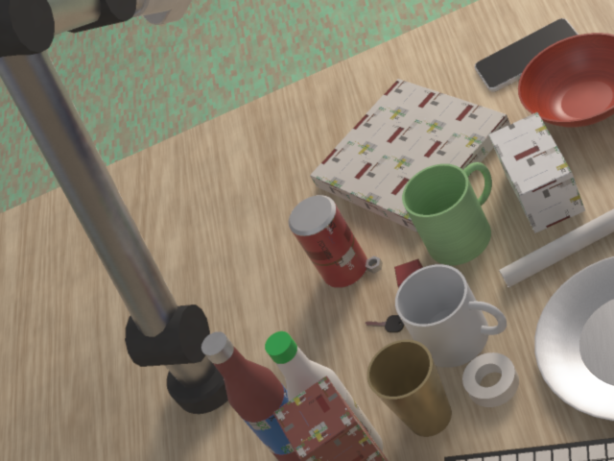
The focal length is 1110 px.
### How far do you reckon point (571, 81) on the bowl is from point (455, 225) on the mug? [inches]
Approx. 13 inches.

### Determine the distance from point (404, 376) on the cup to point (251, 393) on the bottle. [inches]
Approx. 7 inches.

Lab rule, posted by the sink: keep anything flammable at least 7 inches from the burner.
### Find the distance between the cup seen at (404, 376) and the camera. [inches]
Approx. 51 inches.

